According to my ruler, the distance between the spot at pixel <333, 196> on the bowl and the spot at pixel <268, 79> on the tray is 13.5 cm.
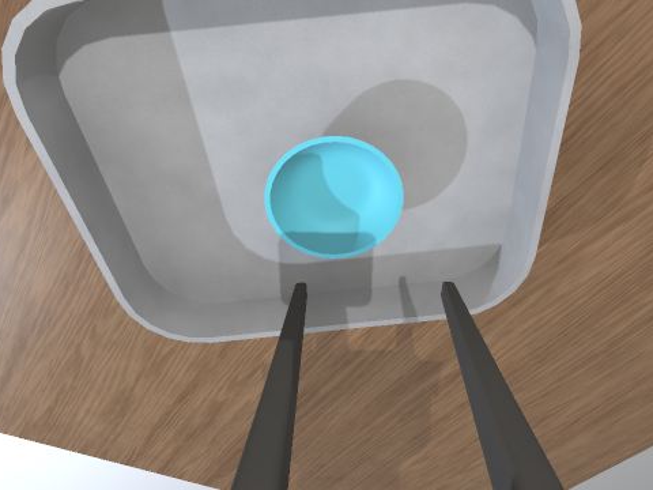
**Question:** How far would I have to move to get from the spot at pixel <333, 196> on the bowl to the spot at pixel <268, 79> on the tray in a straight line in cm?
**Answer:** 13.5 cm

